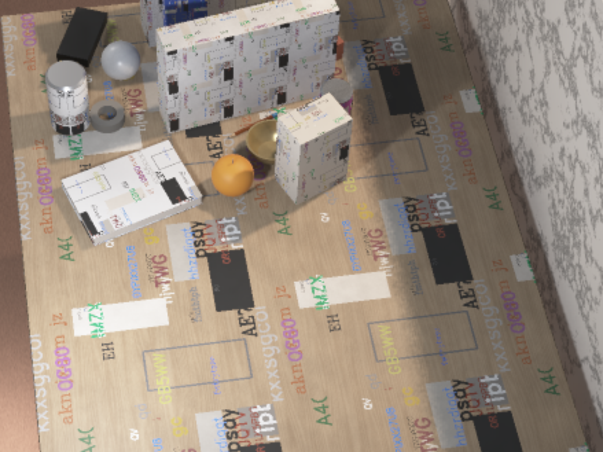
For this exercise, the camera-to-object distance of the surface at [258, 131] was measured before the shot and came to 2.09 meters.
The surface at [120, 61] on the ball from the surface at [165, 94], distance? Straight line: 0.1 meters.
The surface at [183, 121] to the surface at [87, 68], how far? I get 0.17 meters.
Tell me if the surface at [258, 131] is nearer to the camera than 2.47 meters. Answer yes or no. Yes
